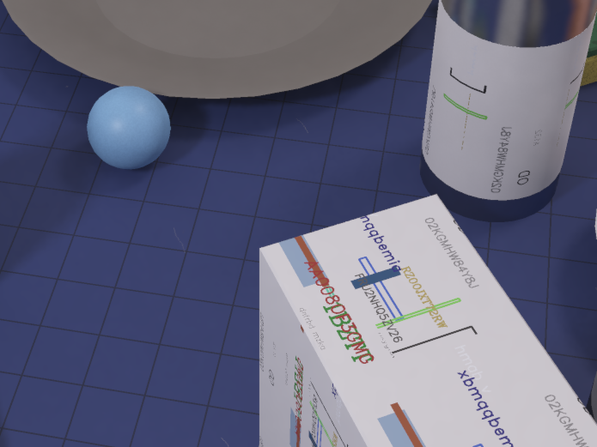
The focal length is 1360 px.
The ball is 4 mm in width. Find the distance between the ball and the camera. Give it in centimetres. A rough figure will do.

Approx. 63 cm

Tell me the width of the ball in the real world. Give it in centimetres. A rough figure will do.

4 mm can't be right. It looks like about 4 cm.

